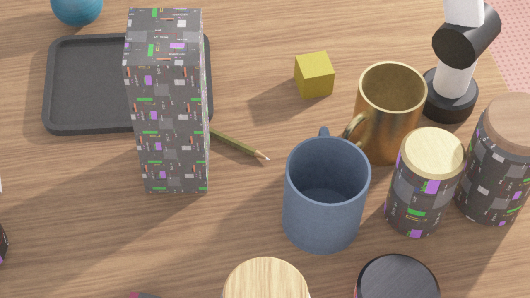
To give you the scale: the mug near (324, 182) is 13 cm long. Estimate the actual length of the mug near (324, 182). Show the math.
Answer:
True size ≈ 13.0 cm (given)
No estimate is needed, so the answer is 13.0 cm.
